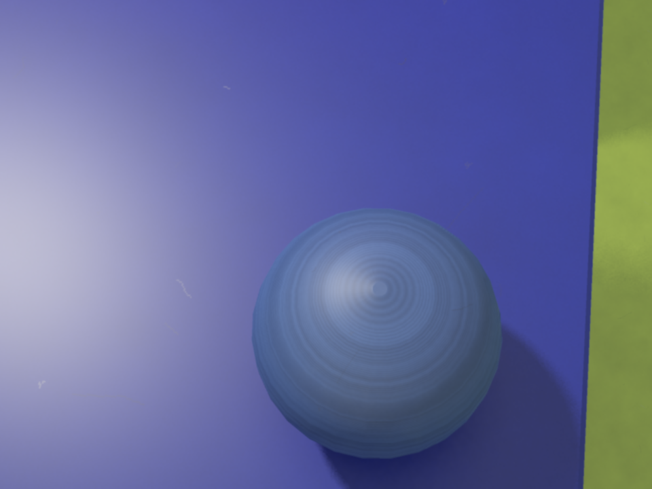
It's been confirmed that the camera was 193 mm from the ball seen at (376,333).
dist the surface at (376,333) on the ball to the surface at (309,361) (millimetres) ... 16
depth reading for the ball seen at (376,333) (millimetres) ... 193
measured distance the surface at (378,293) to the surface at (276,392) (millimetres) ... 36
